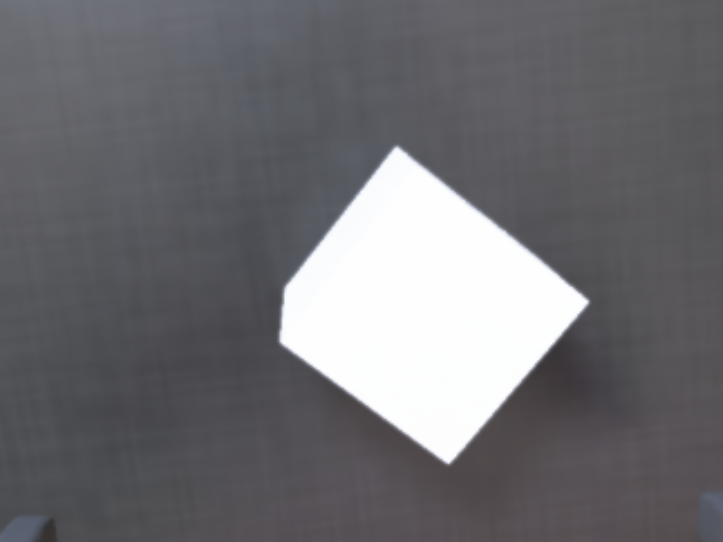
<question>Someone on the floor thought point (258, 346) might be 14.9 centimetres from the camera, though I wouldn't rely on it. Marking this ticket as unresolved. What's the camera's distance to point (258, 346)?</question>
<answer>15.7 centimetres</answer>
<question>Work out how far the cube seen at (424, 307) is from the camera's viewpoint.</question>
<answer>12.6 centimetres</answer>
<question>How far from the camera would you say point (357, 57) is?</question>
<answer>14.7 centimetres</answer>
